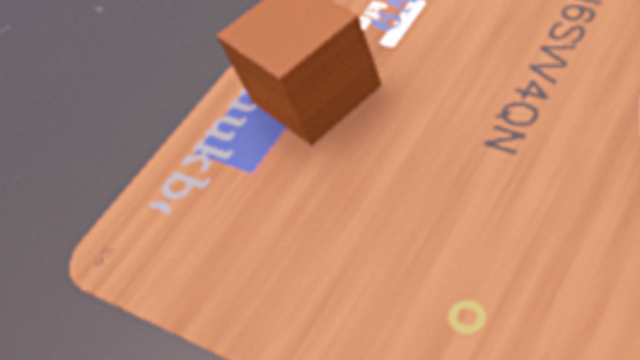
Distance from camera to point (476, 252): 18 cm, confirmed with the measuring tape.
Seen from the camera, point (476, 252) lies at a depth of 18 cm.
